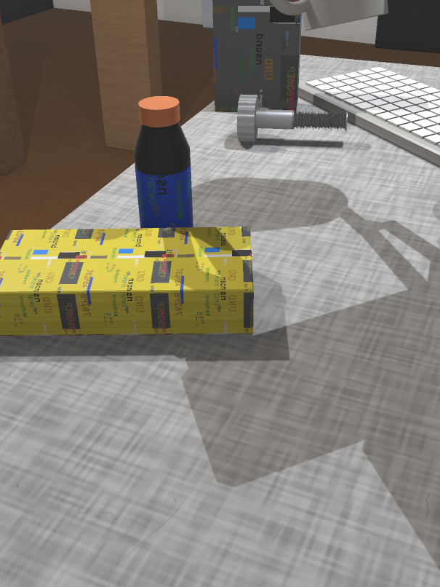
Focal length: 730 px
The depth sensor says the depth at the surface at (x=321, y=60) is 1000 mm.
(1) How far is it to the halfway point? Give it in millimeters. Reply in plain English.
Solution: That would be 500 mm.
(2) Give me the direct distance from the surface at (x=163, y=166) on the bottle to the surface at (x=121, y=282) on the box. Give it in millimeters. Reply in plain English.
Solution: Going straight from the surface at (x=163, y=166) on the bottle to the surface at (x=121, y=282) on the box covers 103 mm.
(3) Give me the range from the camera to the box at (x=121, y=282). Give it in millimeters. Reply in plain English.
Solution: The distance between the lens and the box at (x=121, y=282) is 476 mm.
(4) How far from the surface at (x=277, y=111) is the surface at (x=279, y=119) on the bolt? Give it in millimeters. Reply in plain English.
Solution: The surface at (x=279, y=119) on the bolt and the surface at (x=277, y=111) are 8 mm apart.
